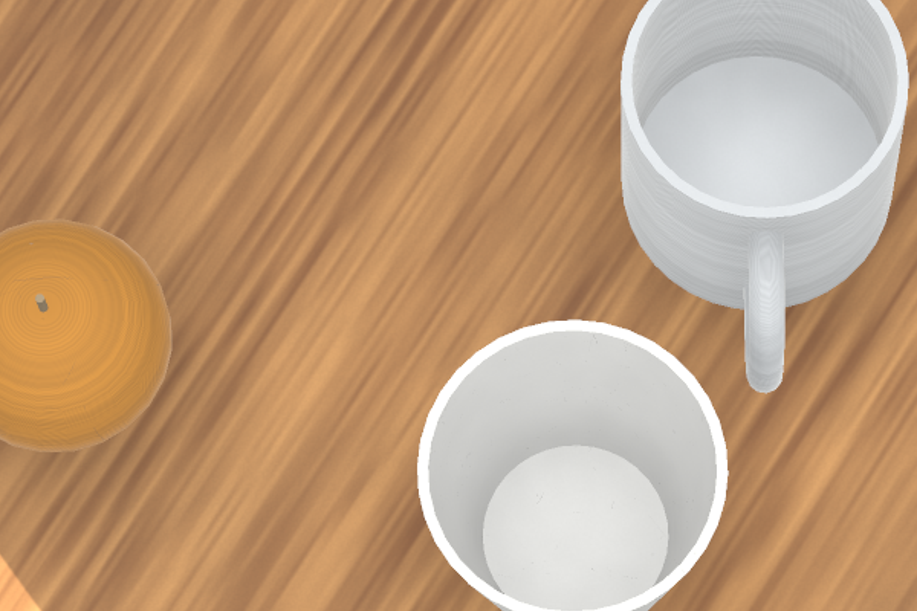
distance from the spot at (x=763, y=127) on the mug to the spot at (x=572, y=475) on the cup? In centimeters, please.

12 cm

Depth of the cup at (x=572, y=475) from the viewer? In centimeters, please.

156 cm

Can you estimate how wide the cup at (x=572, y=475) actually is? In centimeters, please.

9 cm

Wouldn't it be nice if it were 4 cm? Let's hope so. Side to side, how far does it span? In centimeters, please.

9 cm

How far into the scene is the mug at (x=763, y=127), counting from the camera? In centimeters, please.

159 cm

